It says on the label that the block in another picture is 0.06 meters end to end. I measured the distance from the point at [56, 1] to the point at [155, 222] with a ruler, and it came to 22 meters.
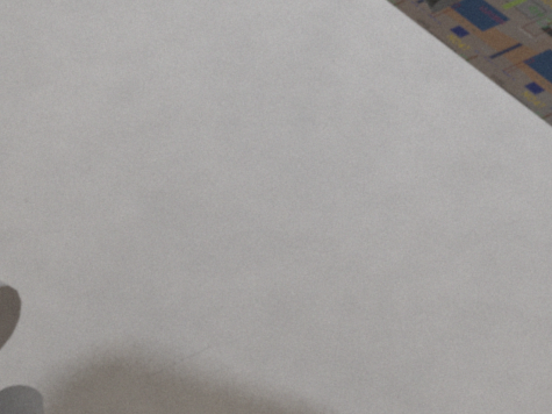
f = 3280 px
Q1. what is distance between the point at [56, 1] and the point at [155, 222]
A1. It looks closer to 0.3 meters, so I'd double-check that 22 meters.

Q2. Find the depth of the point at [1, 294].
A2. 2.08 meters from the camera.

